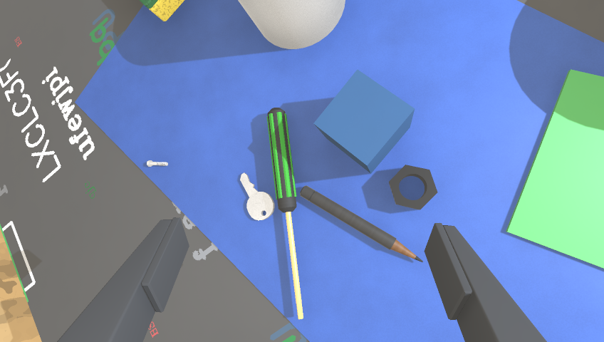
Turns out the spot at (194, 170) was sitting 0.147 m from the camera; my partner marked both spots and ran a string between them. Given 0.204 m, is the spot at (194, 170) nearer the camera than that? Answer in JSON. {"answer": true}
